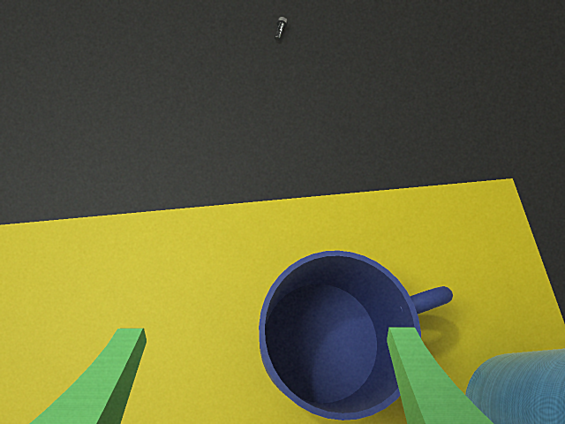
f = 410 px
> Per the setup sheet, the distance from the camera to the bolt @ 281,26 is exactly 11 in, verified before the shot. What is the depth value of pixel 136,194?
9.2 in
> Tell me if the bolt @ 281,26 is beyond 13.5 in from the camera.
no
